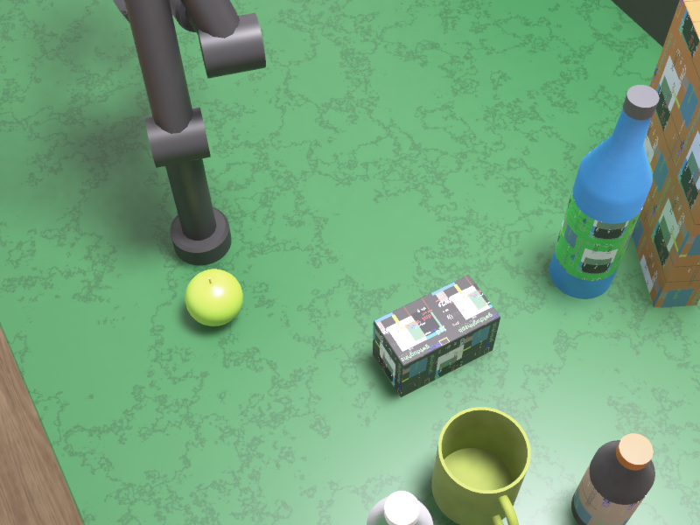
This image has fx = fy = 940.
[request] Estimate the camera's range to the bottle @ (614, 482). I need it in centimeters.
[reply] 86.2
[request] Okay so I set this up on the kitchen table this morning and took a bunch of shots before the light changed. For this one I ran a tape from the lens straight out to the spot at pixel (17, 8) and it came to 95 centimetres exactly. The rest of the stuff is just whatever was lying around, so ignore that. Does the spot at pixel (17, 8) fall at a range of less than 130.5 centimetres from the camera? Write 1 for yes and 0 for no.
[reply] 1
